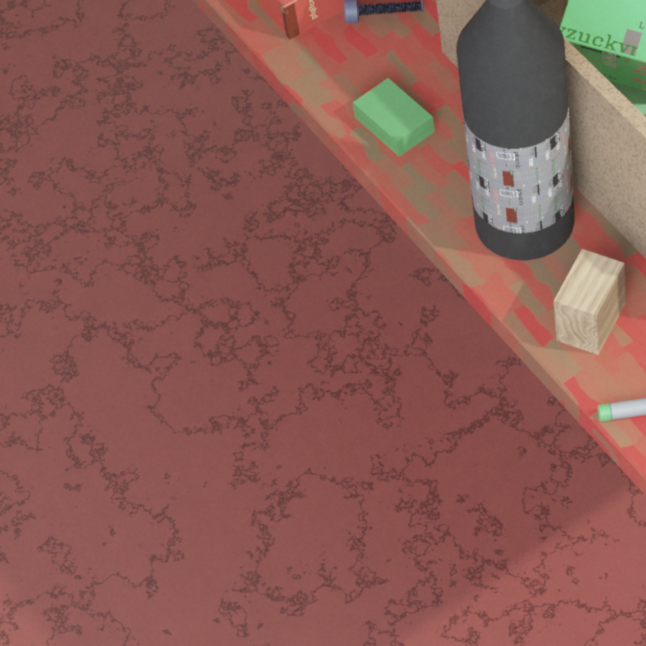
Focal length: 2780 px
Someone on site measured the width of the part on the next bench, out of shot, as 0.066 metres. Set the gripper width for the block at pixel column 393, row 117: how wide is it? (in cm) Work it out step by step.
Depth ≈ 248.2 cm
Endpoints: (376, 136), (410, 97)
Apparent size = √((410 - 376)² + (136 - 97)²) = 52 px
Real size = depth · apparent size / focal length = 248.2 · 52 / 2780 = 4.6 cm
